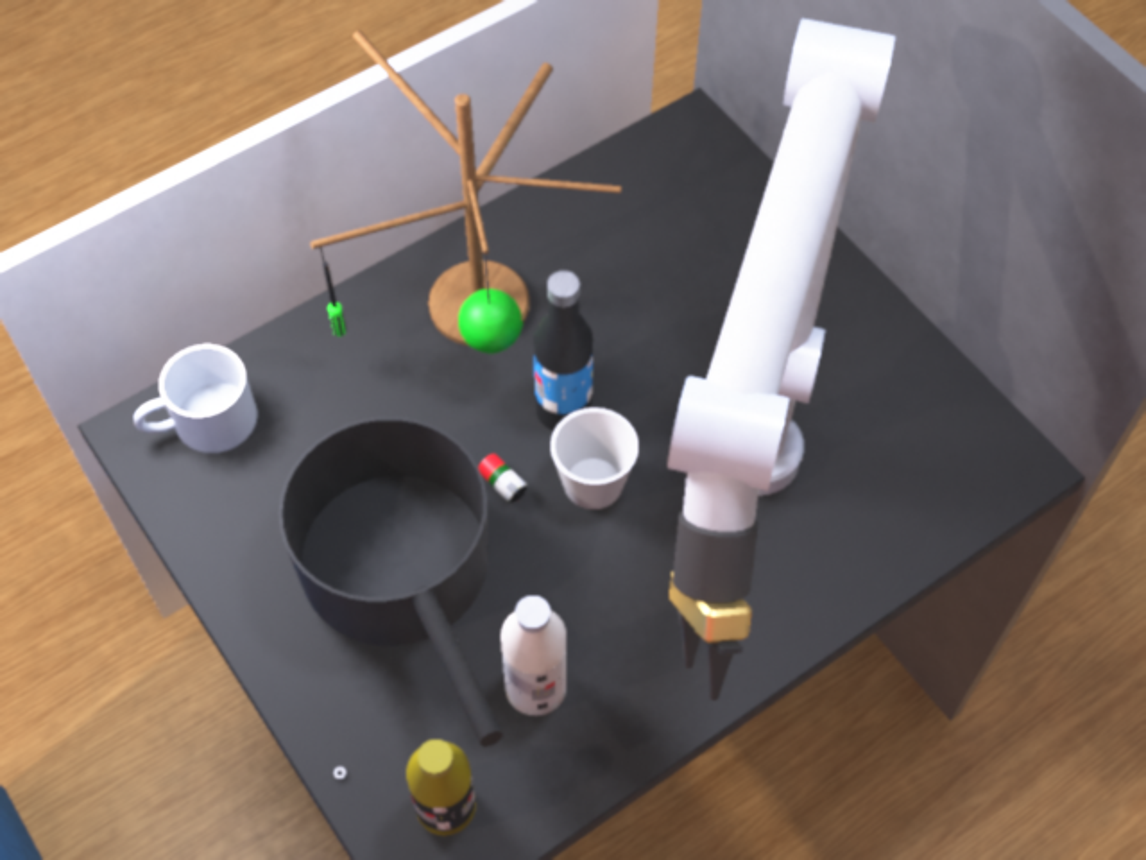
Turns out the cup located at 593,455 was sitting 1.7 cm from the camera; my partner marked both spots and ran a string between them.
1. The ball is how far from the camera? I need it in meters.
Somewhere near 1.6 meters.
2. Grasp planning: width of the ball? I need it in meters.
Just about 0.06 meters.
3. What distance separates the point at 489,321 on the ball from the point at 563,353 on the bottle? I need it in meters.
They're about 0.09 meters apart.
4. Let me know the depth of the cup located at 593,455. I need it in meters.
That 1.7 cm doesn't fit this picture. I'd estimate 1.68 meters.
